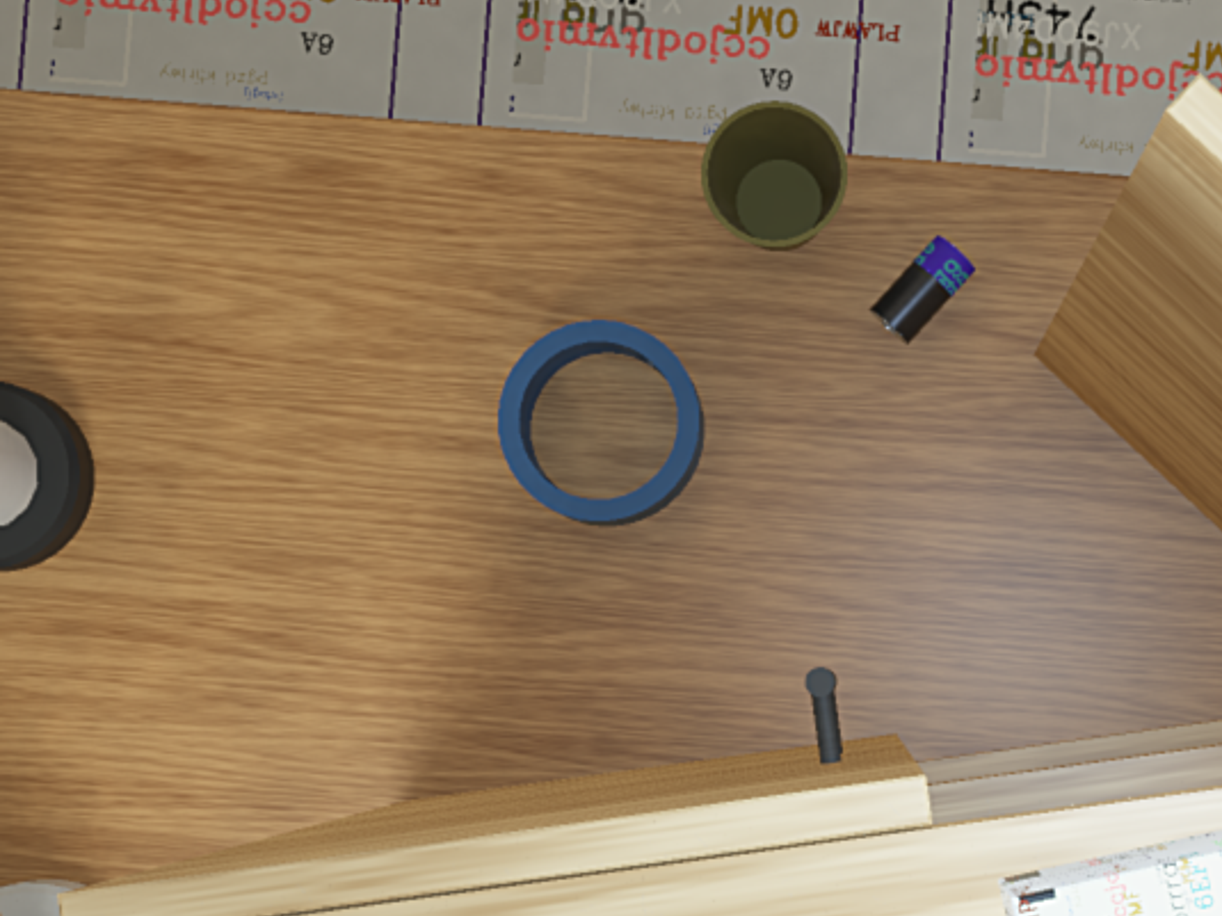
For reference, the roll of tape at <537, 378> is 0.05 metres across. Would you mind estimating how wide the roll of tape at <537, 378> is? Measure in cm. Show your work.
Actual size = 5.0 cm (from the question)
No estimate is needed, so the answer is 5.0 cm.
